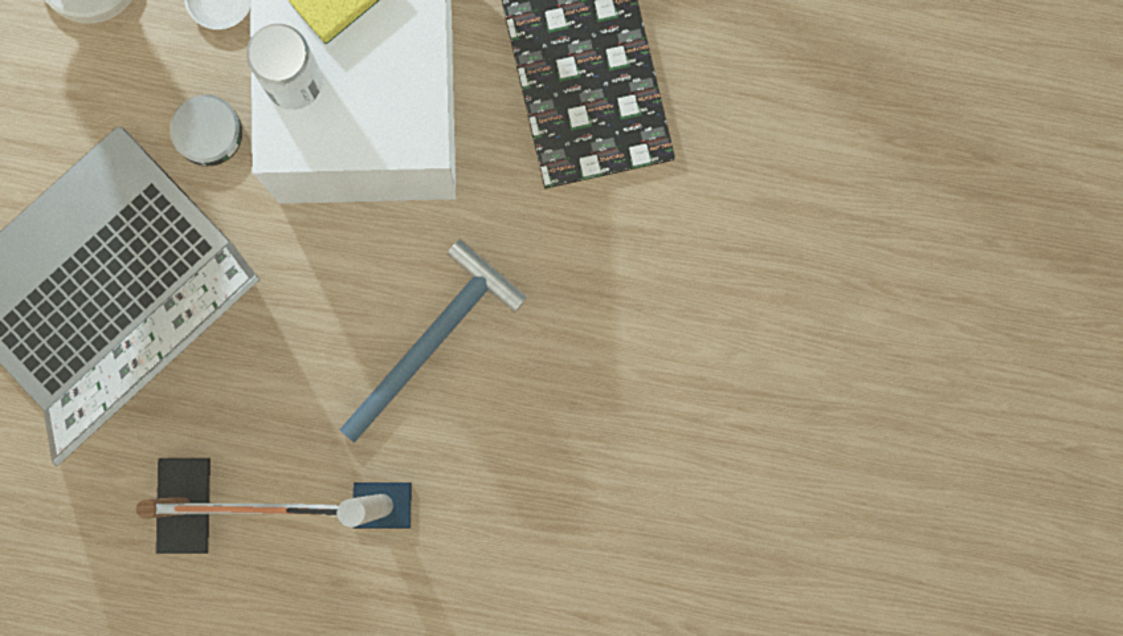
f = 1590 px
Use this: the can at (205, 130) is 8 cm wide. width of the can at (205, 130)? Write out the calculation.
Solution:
Real span = 8.0 cm (from the question)
So the width is 8.0 cm.
